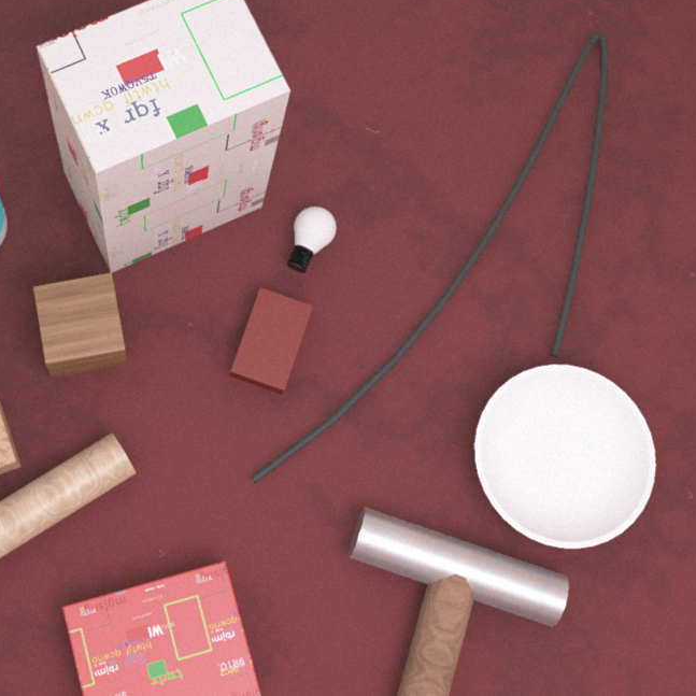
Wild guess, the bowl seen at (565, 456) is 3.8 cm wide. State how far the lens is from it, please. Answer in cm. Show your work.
Real size ≈ 9.4 cm
Edges: (476, 456), (654, 456)
Apparent size = 654 − 476 = 178 px
Focal length ≈ 1330 px
Depth = focal length × real size ÷ apparent size = 1330 × 9.4 ÷ 178 = 70.2 cm
